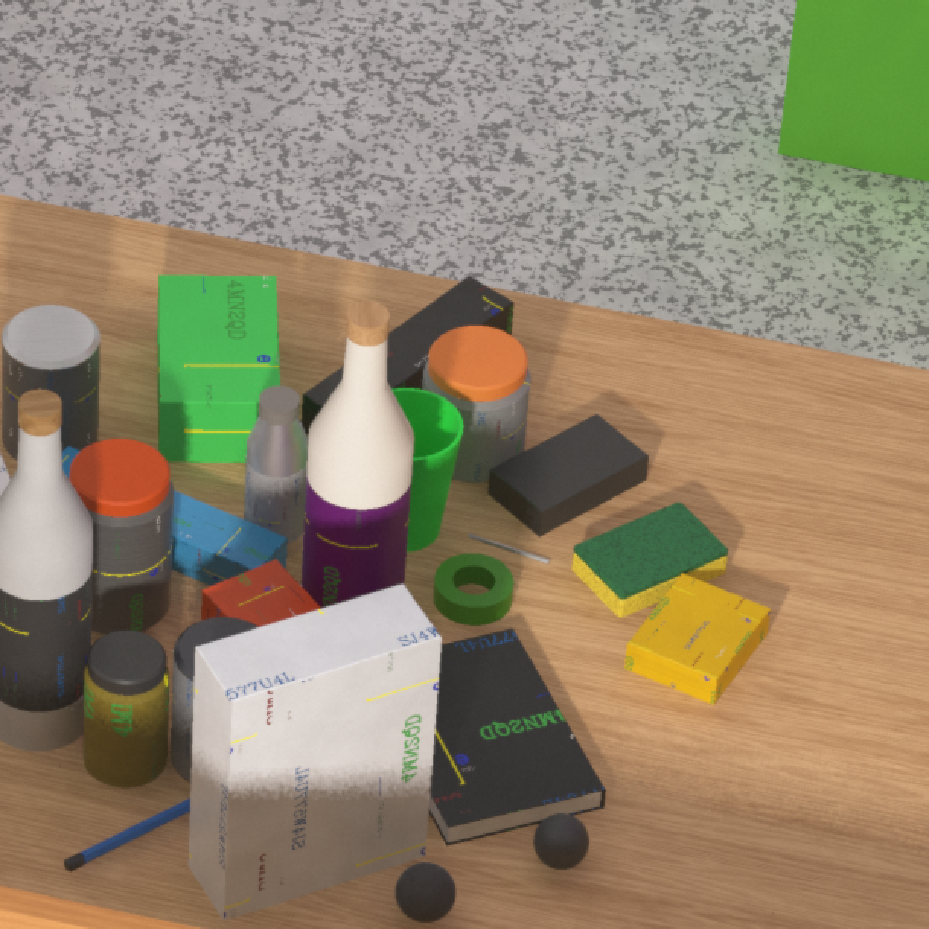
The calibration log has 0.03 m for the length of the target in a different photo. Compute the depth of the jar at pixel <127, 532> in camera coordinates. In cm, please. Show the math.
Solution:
Actual size ~ 14.5 cm
Endpoints: (114, 440), (143, 629)
Size in the image = sqrt((143 - 114)**2 + (629 - 440)**2) = 191 px
Focal length ~ 5610 px
Depth = focal length * actual size / size in the image = 5610 * 14.5 / 191 = 425.9 cm
